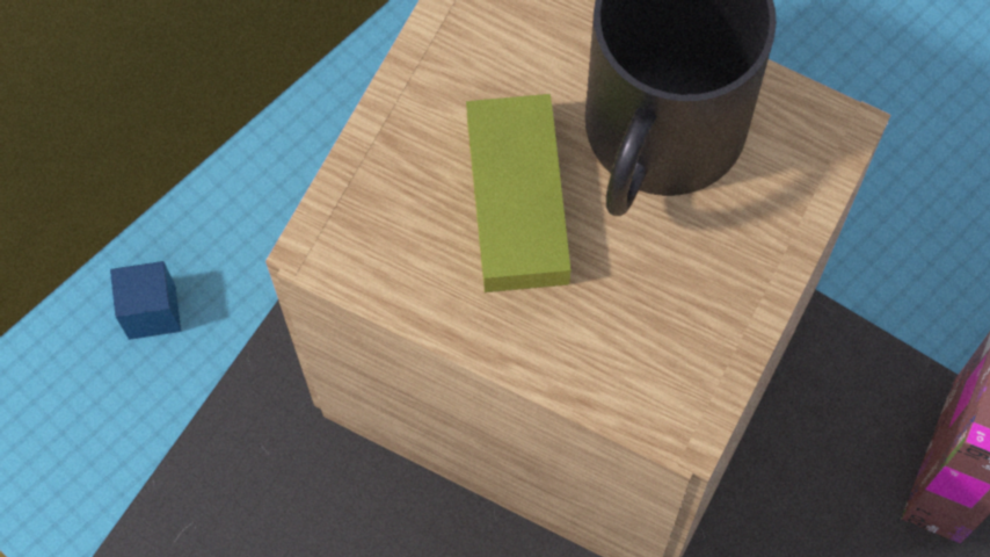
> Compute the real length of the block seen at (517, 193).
9.7 cm.
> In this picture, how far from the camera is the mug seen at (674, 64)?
102.5 cm.
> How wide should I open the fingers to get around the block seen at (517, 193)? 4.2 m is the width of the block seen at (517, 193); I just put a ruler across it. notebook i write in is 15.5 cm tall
It looks closer to 4.2 cm, so I'd double-check that 4.2 m.
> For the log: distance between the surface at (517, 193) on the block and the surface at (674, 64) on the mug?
11.3 cm.
